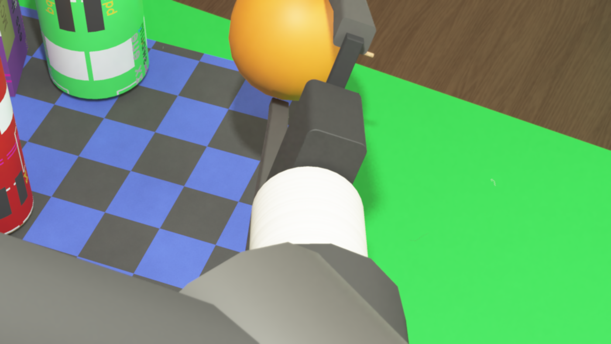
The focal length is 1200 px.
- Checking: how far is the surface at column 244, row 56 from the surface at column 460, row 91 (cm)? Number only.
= 124.1
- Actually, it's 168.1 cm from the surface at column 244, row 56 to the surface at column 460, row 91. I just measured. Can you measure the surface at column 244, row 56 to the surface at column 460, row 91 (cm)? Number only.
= 168.1
